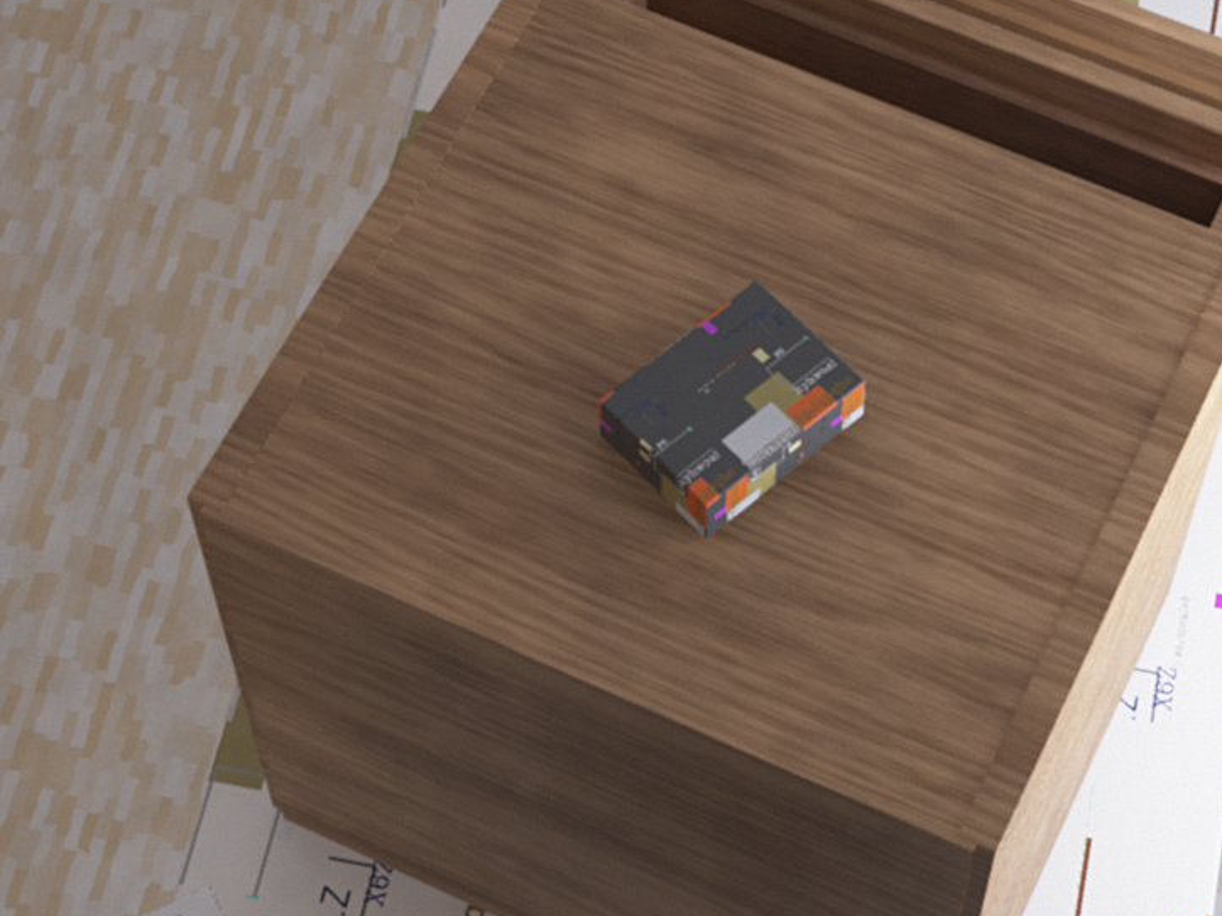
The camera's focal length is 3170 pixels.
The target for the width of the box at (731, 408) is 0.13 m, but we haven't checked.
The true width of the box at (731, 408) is 0.1 m.
